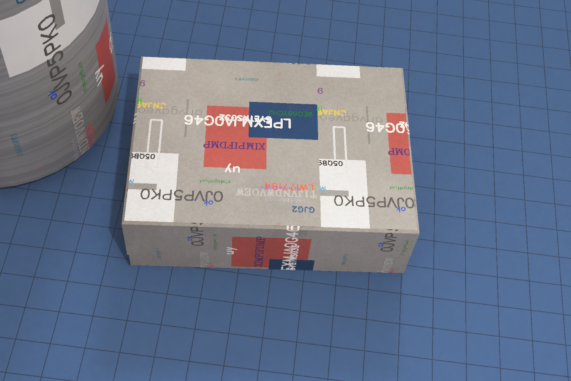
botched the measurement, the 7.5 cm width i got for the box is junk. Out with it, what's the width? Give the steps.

Distance from the camera ≈ 26.3 cm
Opposite edges: (129, 160), (412, 169)
Span in the image = √((412 - 129)² + (169 - 160)²) = 283 px
Focal length ≈ 860 px
Actual span = distance from the camera × span in the image / focal length = 26.3 × 283 / 860 = 8.7 cm
